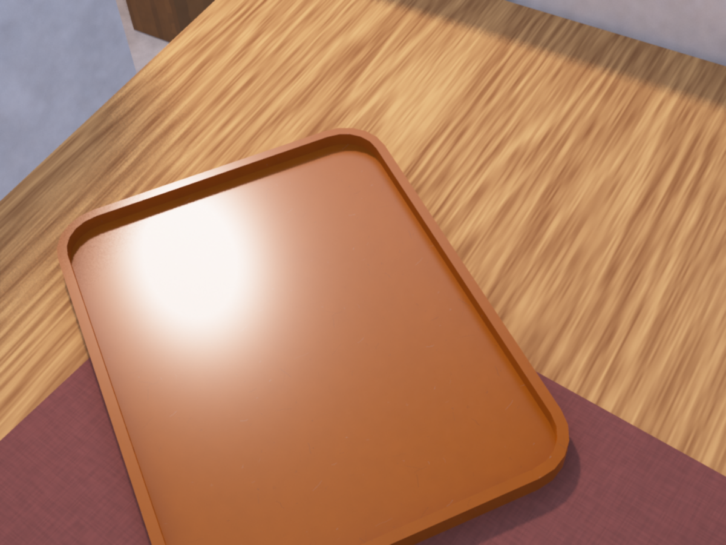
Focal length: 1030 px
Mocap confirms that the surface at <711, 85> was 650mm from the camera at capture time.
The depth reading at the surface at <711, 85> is 650mm.
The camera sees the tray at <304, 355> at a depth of 531mm.
